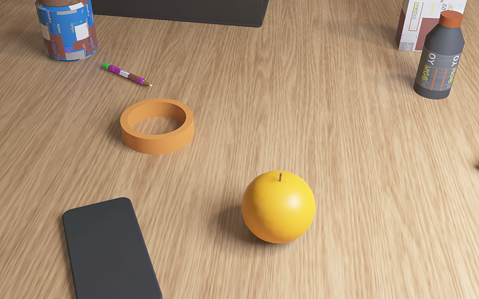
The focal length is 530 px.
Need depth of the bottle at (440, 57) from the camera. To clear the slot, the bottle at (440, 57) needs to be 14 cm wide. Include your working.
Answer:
Real span ≈ 5.2 cm
Endpoints: (422, 49), (459, 59)
Span in the image = sqrt((459 - 422)^2 + (59 - 49)^2) = 38 px
Distance = focal length * real span / span in the image = 530 * 5.2 / 38 = 72.5 cm
